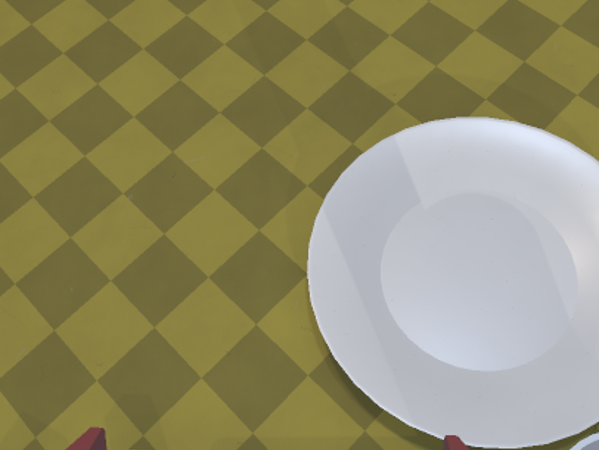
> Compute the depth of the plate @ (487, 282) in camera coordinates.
44.7 cm
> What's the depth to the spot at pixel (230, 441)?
42.3 cm
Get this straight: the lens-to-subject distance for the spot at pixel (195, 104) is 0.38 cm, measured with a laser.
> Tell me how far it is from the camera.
It looks closer to 53.8 cm, so I'd double-check that 0.38 cm.
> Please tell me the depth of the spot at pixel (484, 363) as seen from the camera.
42.4 cm
